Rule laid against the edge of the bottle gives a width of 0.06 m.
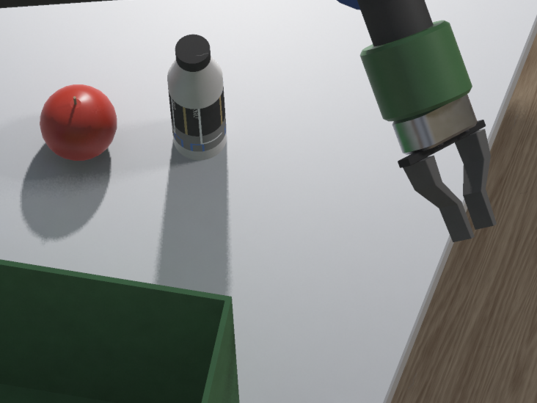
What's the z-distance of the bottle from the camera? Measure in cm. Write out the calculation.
Actual size = 6.0 cm (your figure)
Edge pixels: (169, 99), (223, 94)
Size in pixels = √((223 − 169)² + (99 − 94)²) = 54 px
Focal length ≈ 2730 px
Depth = focal length × actual size / size in pixels = 2730 × 6.0 / 54 = 303.3 cm
